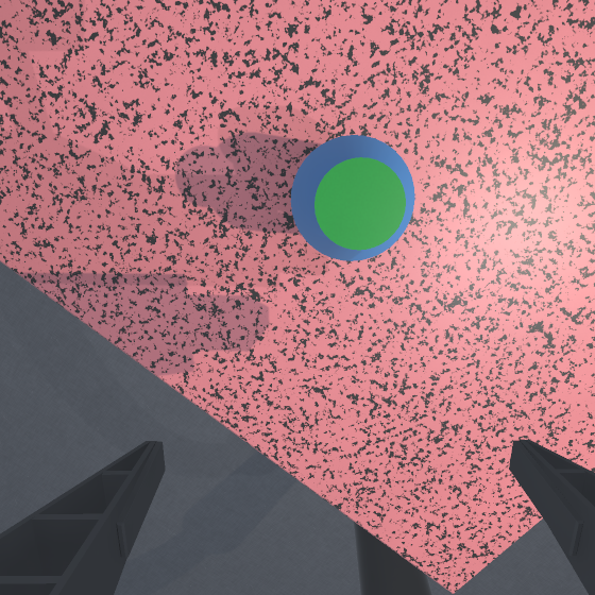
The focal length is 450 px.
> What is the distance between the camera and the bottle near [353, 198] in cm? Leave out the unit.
14.8
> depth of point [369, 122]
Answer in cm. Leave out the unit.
25.3
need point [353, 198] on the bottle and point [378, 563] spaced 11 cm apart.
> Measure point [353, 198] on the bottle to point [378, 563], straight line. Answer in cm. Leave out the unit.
57
